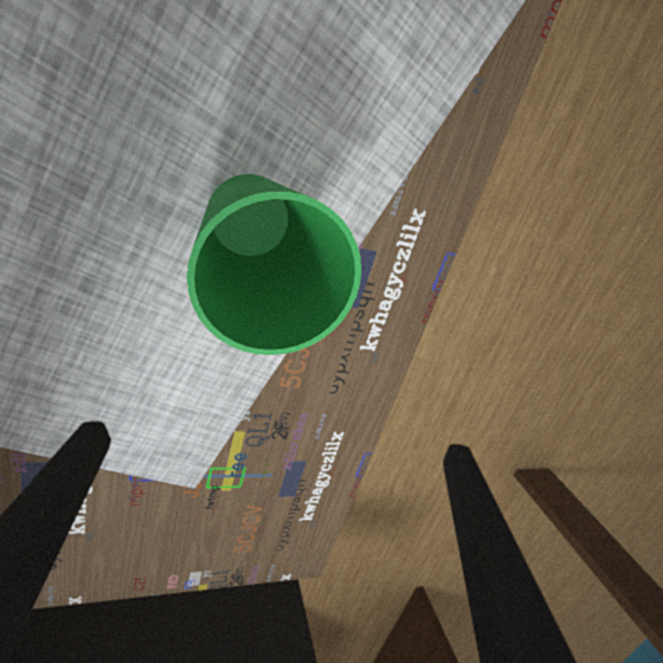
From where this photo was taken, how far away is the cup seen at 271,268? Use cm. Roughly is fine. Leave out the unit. 27
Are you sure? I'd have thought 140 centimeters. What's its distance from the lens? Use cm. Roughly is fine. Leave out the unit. 27
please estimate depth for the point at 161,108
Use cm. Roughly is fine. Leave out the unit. 24
